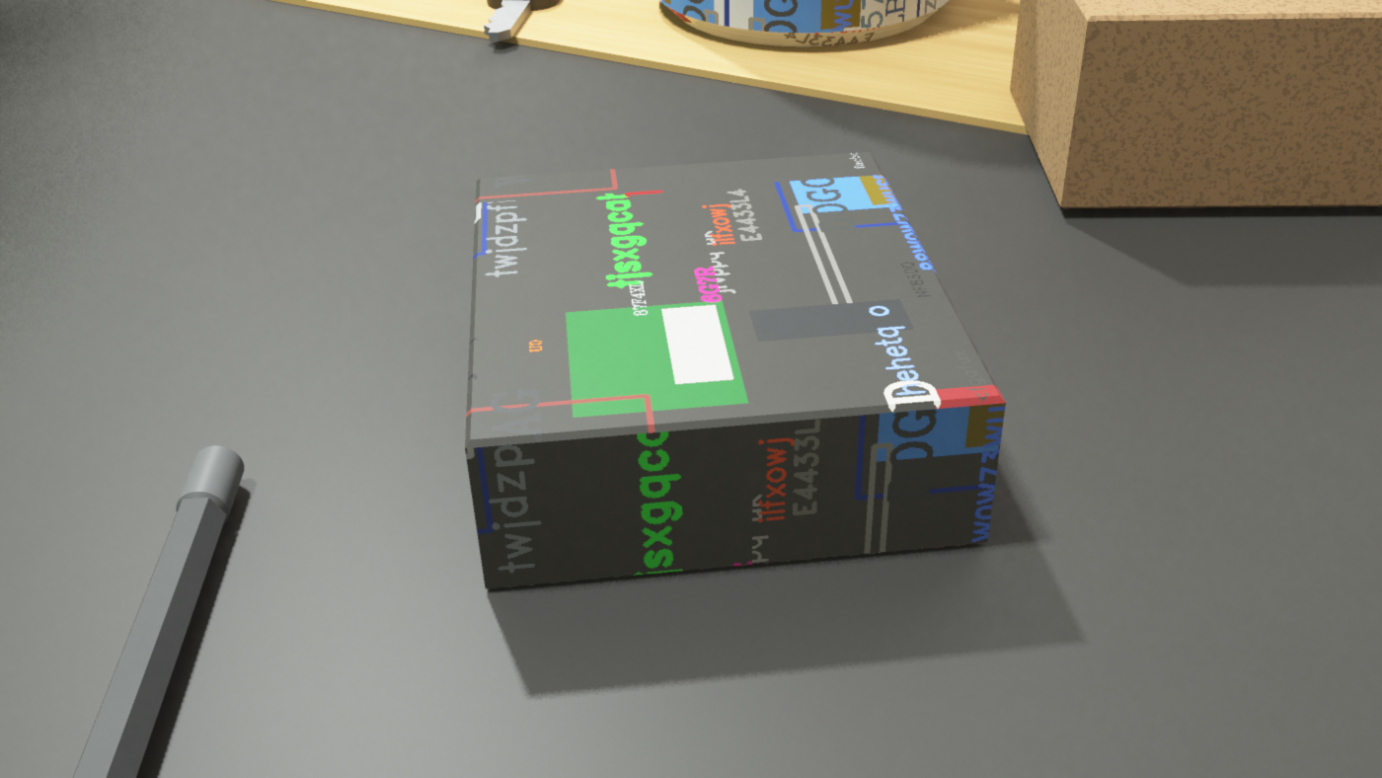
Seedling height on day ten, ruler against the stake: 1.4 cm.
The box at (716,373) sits 19.3 cm from the camera.
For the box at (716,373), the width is 7.3 cm.
